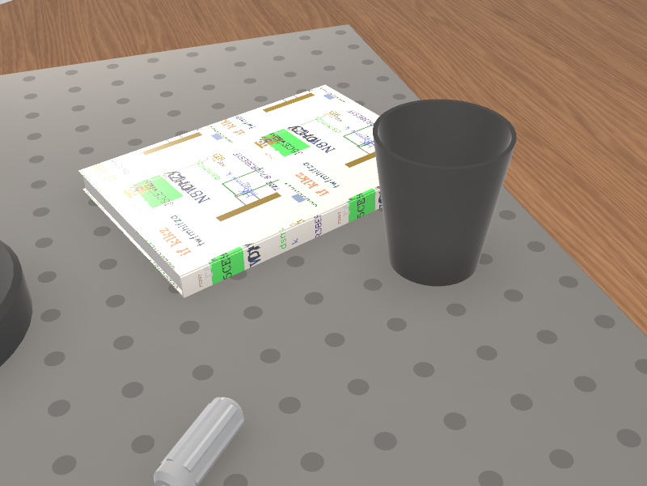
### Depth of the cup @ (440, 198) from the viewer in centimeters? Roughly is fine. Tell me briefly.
Maybe 47 cm.

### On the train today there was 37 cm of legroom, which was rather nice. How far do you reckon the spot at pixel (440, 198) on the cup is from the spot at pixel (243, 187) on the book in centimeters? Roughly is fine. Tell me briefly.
Around 17 cm.

